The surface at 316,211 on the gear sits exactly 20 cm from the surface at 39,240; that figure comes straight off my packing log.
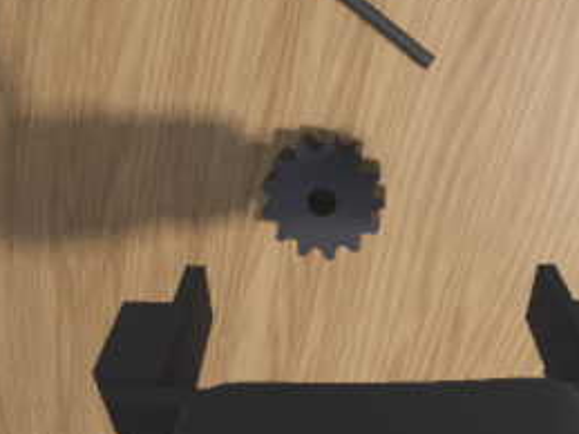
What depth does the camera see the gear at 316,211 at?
It's 31.2 cm away.
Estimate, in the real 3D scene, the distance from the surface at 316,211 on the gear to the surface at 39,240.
It comes to 20 cm.
